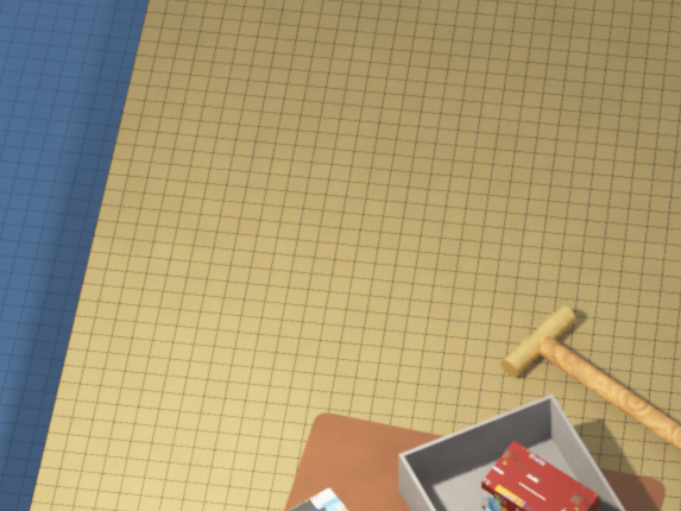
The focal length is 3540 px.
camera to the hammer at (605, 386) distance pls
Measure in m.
4.22 m.

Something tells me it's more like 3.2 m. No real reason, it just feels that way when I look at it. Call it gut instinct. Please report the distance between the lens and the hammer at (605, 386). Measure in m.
4.22 m.

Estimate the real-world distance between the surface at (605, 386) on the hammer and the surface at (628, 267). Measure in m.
0.2 m.

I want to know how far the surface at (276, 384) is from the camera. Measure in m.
4.26 m.

